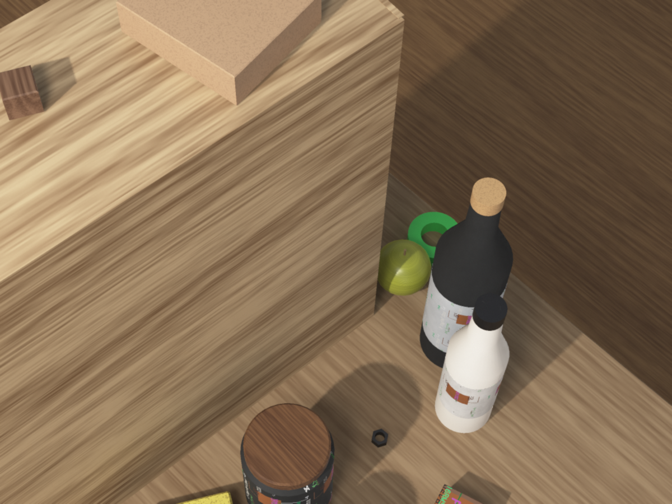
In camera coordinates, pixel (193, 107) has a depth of 88.8 cm.
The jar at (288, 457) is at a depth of 114.1 cm.
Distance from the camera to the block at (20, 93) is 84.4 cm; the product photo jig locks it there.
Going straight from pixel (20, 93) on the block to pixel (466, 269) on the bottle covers 46.5 cm.
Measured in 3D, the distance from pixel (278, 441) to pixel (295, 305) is 13.1 cm.
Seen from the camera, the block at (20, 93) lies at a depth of 84.4 cm.
